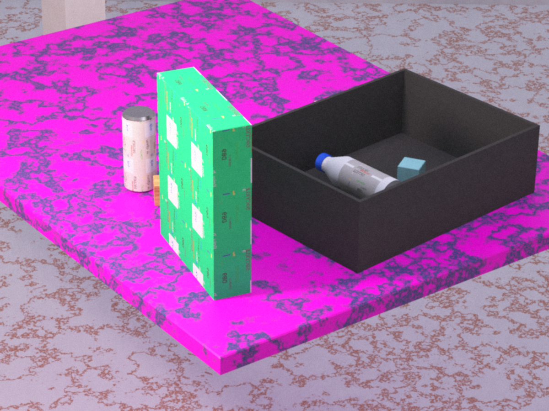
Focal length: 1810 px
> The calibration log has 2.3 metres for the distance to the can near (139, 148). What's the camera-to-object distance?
2.3 metres
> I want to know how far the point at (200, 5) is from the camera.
2.92 metres
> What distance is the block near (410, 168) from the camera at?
2.33 metres
